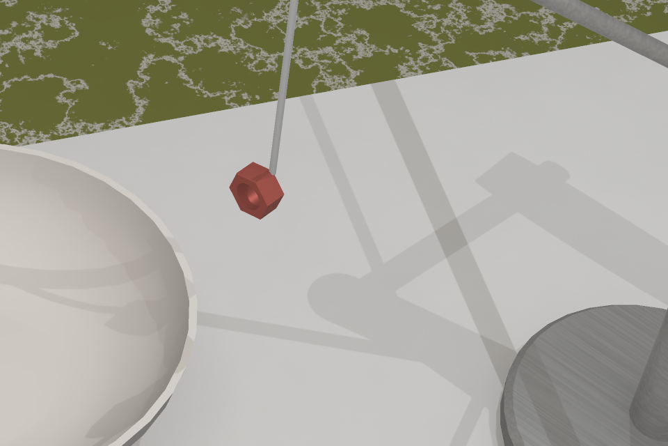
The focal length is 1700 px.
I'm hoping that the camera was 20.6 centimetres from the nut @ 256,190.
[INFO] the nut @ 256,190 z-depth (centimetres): 58.3
